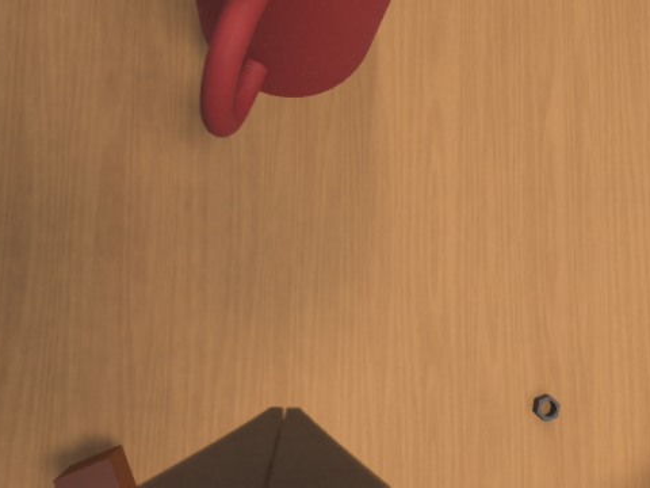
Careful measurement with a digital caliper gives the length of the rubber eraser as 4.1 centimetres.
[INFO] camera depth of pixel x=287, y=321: 24.1 centimetres
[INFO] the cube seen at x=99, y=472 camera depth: 20.9 centimetres
